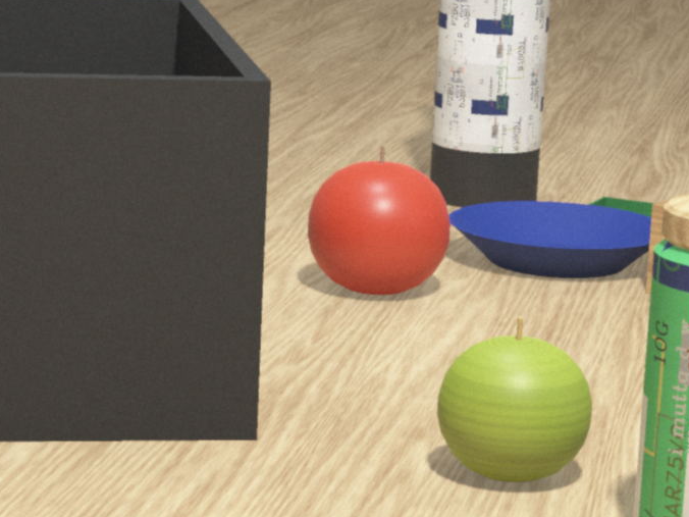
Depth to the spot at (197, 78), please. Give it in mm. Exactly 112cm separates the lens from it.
1120 millimeters
